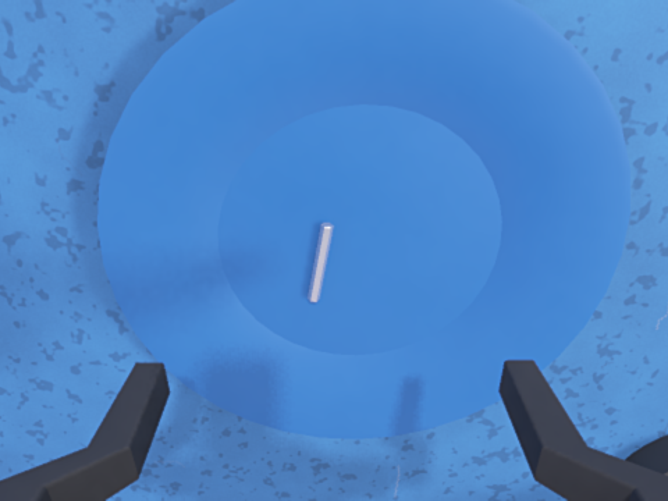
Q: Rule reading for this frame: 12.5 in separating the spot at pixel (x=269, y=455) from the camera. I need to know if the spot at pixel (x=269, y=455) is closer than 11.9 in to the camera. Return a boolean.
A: False
